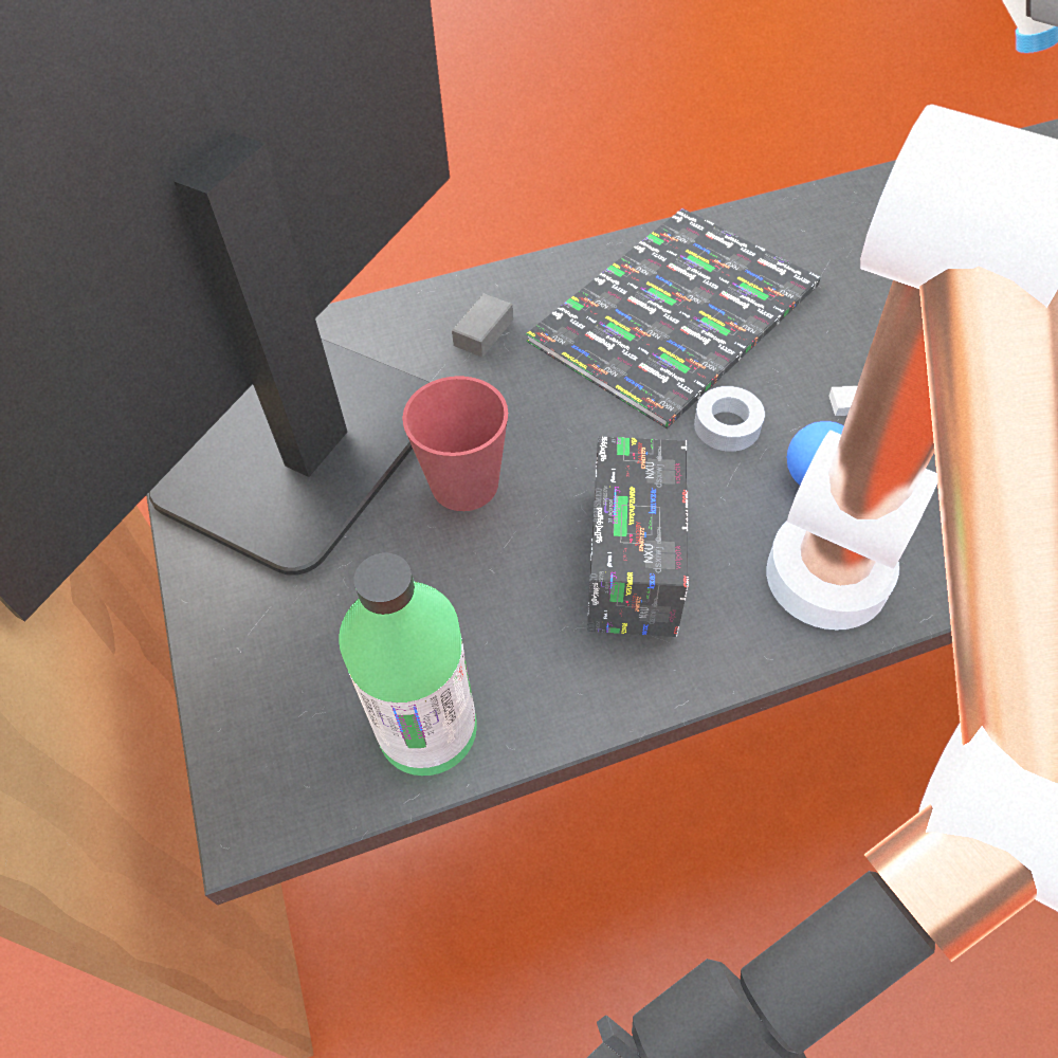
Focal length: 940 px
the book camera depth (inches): 34
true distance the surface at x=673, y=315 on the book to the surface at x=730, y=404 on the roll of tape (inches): 4.6
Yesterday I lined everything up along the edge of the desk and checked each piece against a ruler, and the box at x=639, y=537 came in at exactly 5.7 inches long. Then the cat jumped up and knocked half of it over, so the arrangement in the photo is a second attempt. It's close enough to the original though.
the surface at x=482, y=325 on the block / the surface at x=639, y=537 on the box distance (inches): 11.8
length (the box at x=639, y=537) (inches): 5.7
